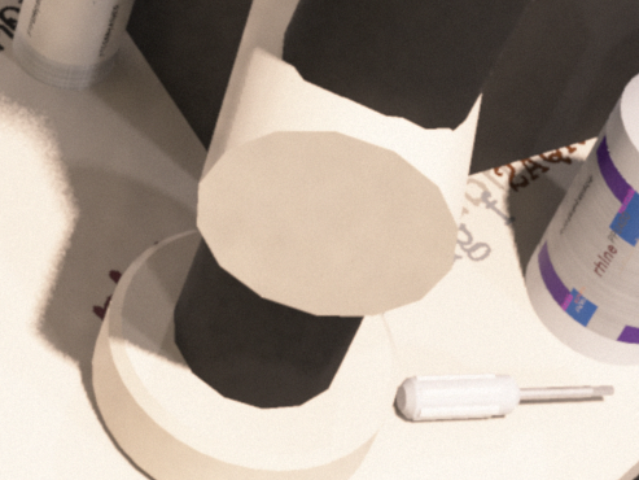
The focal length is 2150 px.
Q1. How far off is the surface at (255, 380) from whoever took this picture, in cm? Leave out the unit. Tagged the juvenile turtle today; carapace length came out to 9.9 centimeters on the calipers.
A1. 75.4

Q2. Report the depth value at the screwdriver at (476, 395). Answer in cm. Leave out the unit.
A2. 82.3

